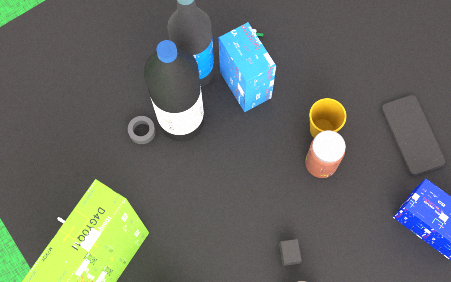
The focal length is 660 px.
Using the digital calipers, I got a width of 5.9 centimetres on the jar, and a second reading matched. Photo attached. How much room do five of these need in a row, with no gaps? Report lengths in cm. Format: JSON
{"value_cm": 29.5}

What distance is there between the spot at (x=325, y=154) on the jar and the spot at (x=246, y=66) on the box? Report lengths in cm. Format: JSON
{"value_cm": 20.2}

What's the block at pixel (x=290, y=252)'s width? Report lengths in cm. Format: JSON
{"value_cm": 3.3}

